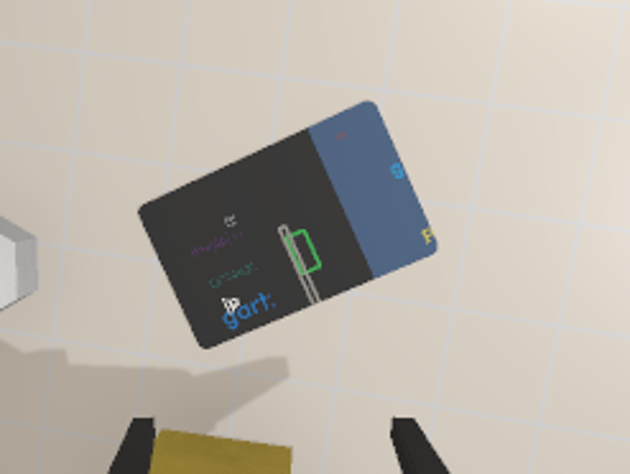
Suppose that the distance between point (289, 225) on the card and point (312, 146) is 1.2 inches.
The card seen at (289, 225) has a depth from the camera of 9.9 inches.
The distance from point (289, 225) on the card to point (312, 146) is 1.2 inches.
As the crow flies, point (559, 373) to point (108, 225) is 7 inches.
